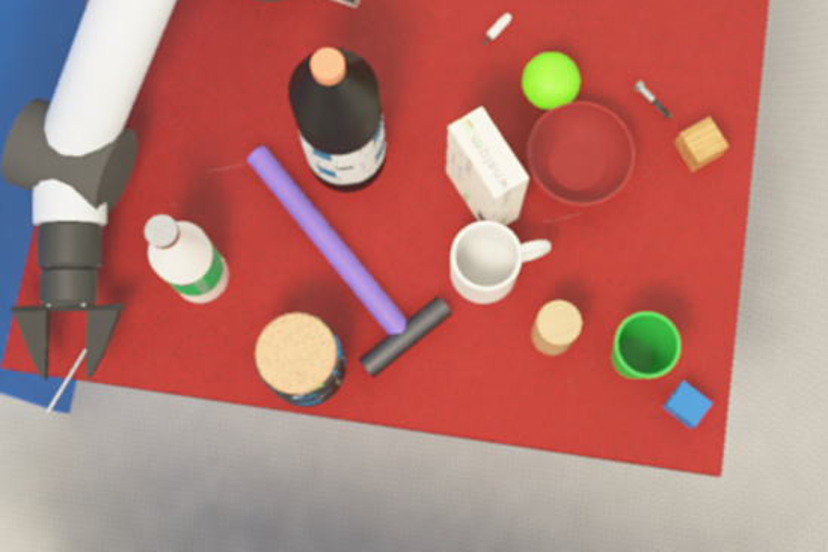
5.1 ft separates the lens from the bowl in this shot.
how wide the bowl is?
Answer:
Around 0.4 ft.
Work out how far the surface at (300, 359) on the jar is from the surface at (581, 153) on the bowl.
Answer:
Around 1.4 ft.
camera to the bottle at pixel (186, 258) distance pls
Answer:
Around 4.4 ft.
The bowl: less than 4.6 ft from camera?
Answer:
No.
